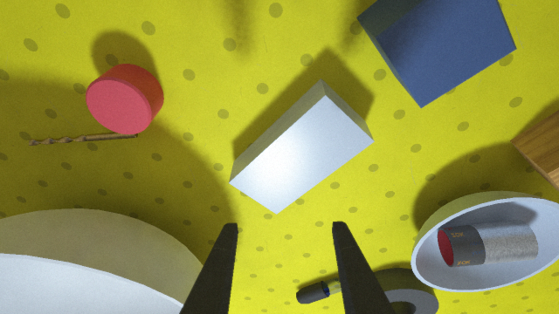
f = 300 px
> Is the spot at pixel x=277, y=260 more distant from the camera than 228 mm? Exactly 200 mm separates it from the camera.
nope
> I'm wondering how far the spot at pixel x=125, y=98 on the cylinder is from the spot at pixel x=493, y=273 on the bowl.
It comes to 218 mm.
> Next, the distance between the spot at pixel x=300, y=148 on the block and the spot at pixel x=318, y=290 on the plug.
I get 128 mm.
